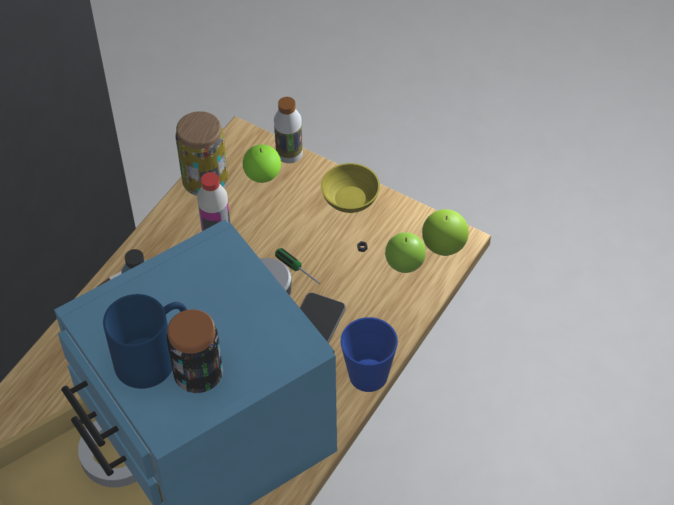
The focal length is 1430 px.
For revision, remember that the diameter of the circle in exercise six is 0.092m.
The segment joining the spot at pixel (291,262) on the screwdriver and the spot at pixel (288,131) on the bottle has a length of 0.24m.
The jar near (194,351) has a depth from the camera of 1.87m.
